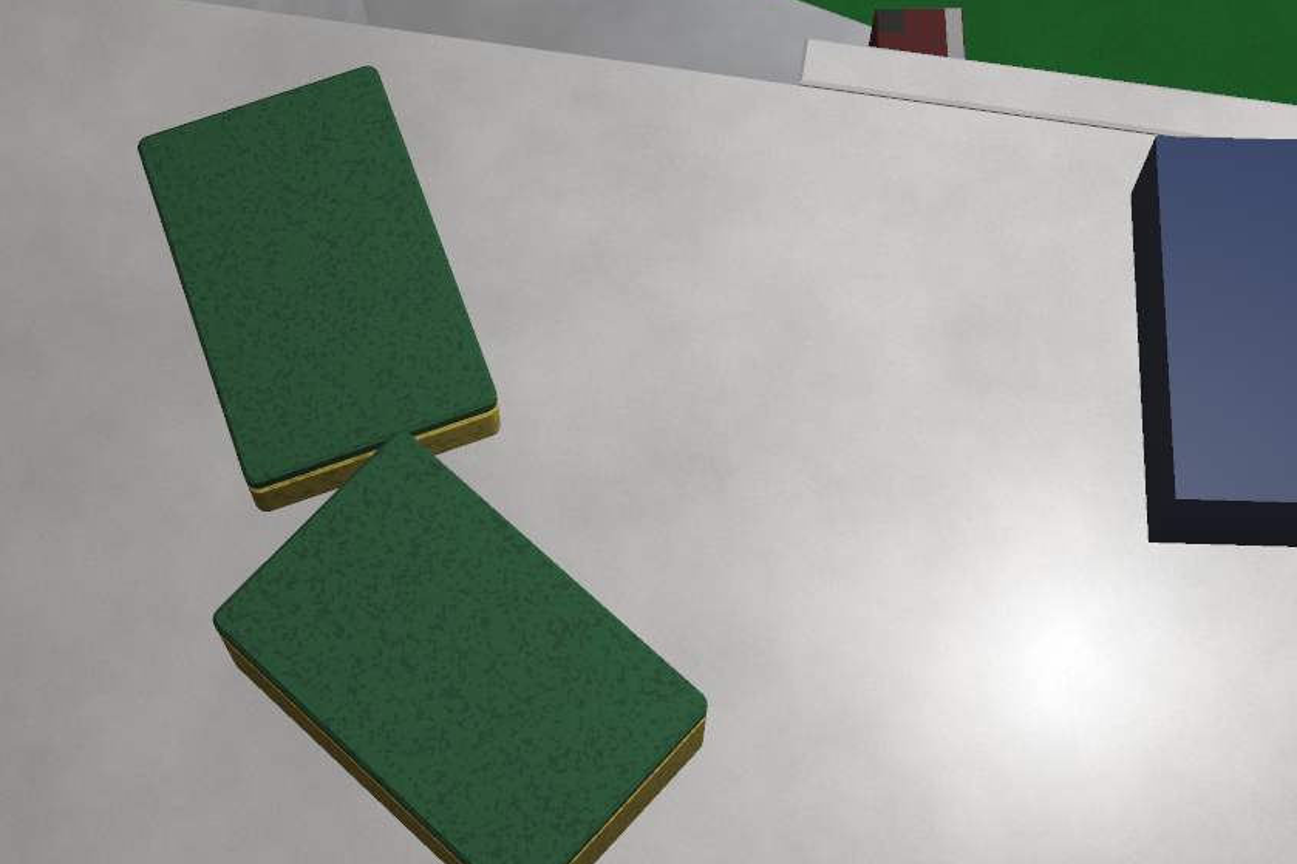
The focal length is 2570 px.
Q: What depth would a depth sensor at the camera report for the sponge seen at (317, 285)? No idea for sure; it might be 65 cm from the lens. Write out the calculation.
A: True size: about 6.3 cm
Opposite edges: (197, 327), (442, 245)
Apparent size = sqrt((442 - 197)^2 + (327 - 245)^2) = 258 px
Depth = focal length * true size / apparent size = 2570 * 6.3 / 258 = 62.8 cm
